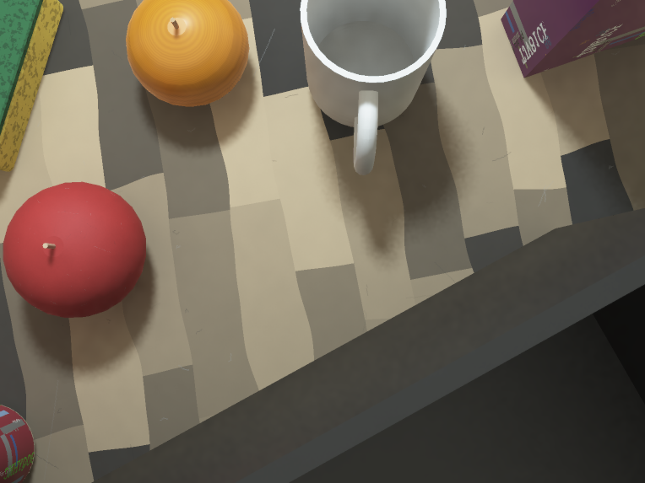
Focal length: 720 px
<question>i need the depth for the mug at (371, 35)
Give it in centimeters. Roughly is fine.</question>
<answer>43 cm</answer>
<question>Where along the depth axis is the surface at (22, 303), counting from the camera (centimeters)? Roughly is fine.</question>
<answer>43 cm</answer>
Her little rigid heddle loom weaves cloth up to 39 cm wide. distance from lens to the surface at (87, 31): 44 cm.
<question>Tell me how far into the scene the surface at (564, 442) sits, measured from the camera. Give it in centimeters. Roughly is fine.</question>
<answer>42 cm</answer>
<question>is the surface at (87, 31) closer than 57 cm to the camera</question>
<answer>yes</answer>
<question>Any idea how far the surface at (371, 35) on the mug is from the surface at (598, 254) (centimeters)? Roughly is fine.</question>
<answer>23 cm</answer>
